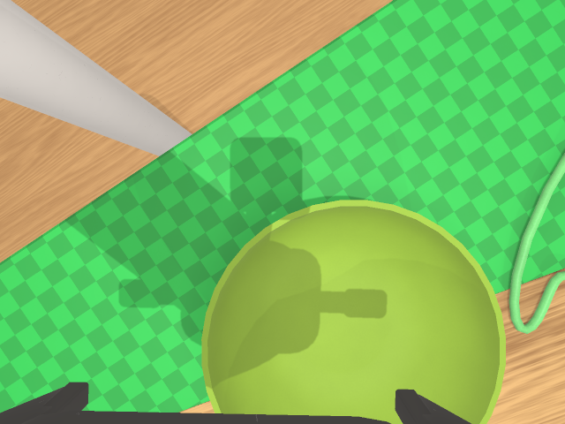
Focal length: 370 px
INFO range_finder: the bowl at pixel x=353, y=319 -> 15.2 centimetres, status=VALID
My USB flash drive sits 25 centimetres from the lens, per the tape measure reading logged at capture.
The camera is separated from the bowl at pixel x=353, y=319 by 15.2 centimetres.
